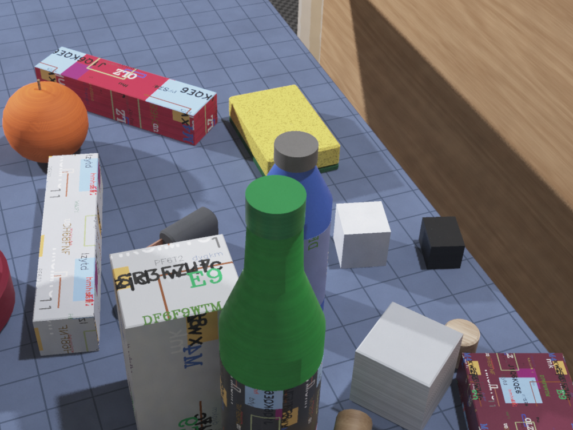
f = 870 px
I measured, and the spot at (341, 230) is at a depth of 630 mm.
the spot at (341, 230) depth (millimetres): 630
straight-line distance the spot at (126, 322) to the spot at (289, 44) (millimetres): 504
